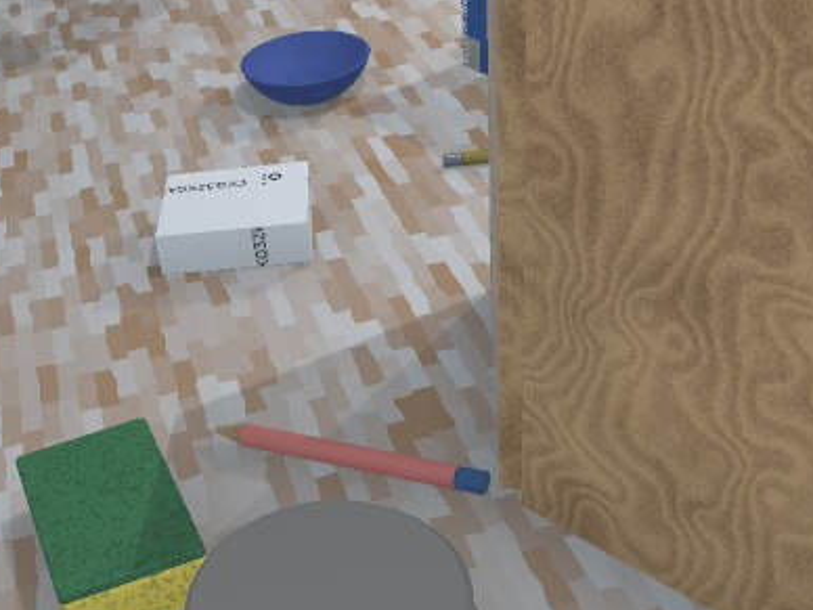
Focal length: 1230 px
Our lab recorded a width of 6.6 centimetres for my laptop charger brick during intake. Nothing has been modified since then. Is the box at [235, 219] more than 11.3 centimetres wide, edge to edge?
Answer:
No
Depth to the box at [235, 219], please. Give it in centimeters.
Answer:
70.5
